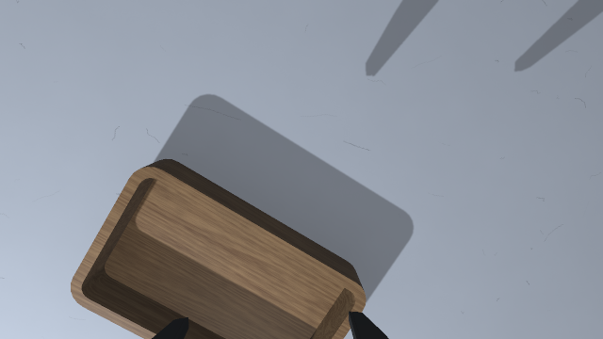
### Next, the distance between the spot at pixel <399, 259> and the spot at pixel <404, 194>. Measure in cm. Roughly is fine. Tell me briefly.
Straight line: 5 centimetres.

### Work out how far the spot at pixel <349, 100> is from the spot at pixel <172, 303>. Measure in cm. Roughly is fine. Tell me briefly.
Estimated: 18 centimetres.

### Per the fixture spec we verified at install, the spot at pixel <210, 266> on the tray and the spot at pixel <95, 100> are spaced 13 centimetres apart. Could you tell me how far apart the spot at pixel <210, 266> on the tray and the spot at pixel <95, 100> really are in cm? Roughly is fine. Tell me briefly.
According to the information above, 13 centimetres.

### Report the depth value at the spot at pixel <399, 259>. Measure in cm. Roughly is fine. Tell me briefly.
27 centimetres from the camera.

